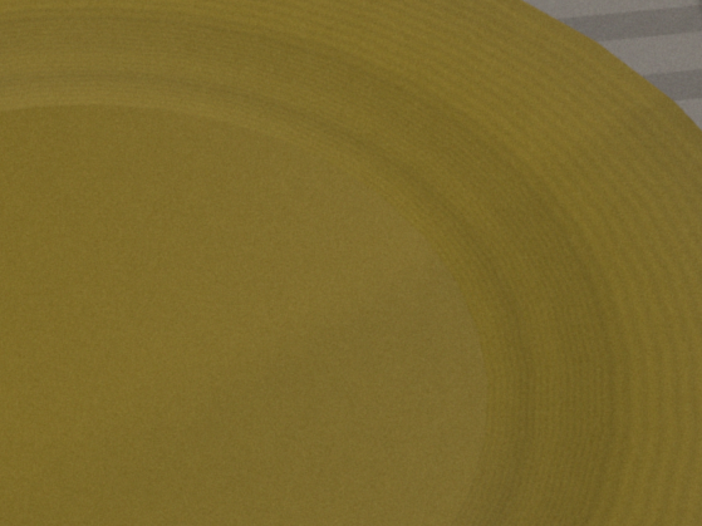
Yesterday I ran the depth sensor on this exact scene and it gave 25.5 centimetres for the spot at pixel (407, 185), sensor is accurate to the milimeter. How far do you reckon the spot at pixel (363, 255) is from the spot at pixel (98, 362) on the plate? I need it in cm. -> 3.7 centimetres
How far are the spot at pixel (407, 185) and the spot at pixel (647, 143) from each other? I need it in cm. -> 3.1 centimetres
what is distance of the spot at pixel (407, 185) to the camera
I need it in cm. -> 25.5 centimetres
